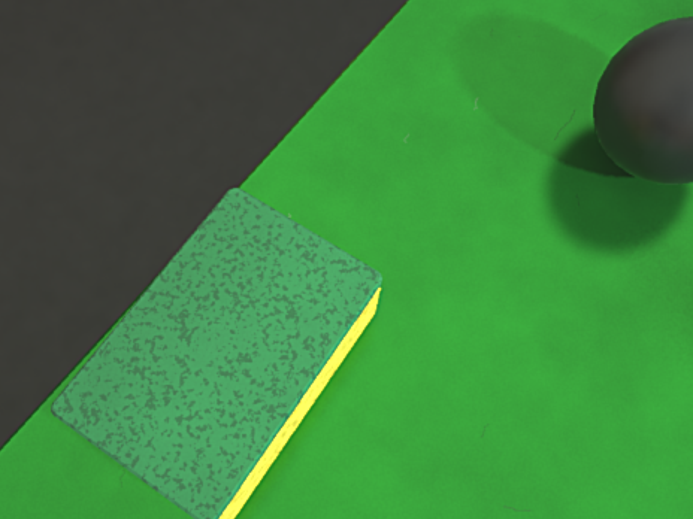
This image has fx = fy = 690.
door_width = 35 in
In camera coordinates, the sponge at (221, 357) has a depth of 9.4 in.
